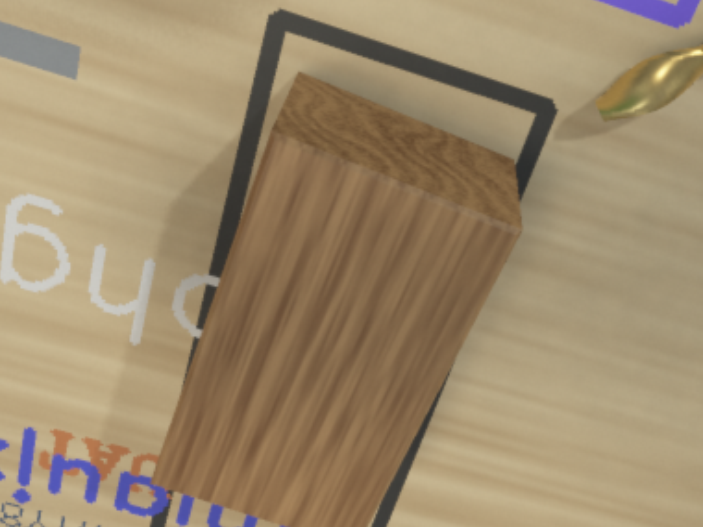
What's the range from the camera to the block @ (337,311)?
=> Around 15.8 cm.
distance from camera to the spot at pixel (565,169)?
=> It's about 17.5 cm away.
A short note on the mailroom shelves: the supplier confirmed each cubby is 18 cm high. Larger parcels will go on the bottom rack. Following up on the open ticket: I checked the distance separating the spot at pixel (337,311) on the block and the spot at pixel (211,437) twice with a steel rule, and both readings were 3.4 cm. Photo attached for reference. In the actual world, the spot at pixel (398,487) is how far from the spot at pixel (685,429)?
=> Straight line: 6.1 cm.
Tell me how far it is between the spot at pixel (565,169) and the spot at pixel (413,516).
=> 8.6 cm
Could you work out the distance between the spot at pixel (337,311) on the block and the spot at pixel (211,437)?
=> 3.4 cm, as you mentioned.
